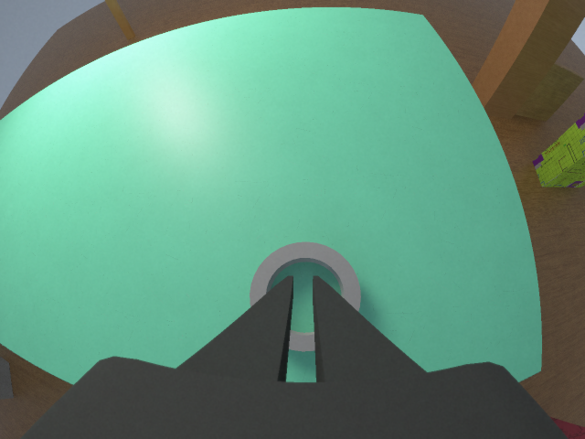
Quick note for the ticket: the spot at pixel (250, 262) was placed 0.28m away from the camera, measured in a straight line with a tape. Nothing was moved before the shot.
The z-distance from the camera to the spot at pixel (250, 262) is 0.28m.
